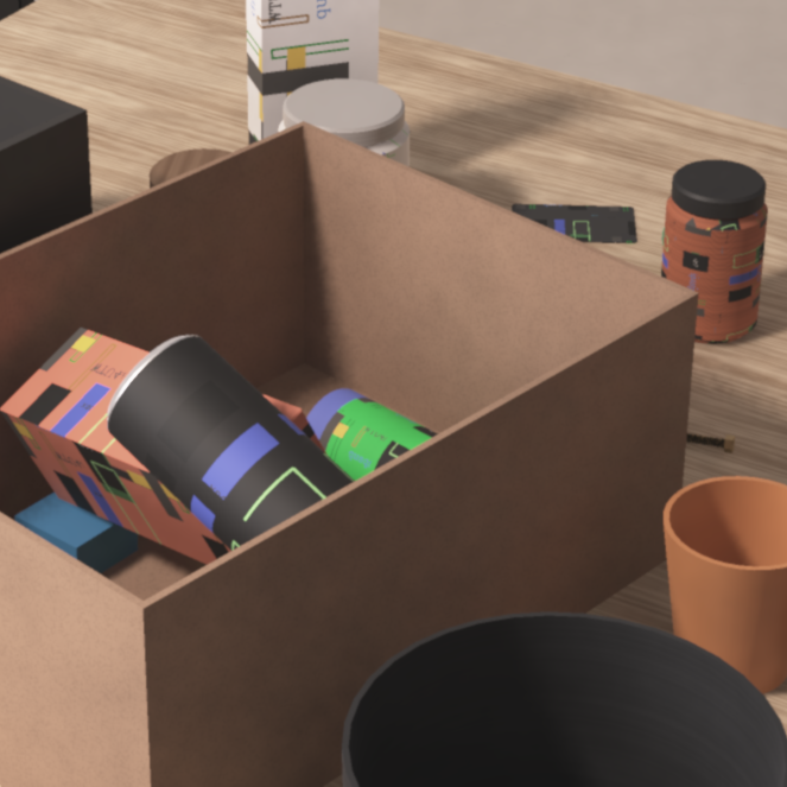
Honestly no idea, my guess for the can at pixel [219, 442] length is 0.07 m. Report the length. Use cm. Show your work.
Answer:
Depth ≈ 127.1 cm
Edges: (135, 366), (293, 515)
Size in pixels = sqrt((293 - 135)^2 + (515 - 366)^2) = 217 px
Focal length ≈ 2640 px
Real size = depth * size in pixels / focal length = 127.1 * 217 / 2640 = 10.4 cm
